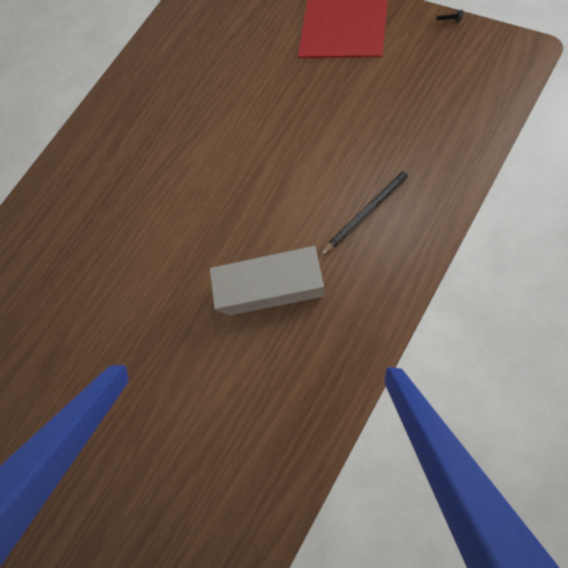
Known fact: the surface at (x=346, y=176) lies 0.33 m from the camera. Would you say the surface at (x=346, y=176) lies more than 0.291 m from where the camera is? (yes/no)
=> yes
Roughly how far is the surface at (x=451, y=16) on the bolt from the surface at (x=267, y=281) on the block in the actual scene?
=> 0.381 m
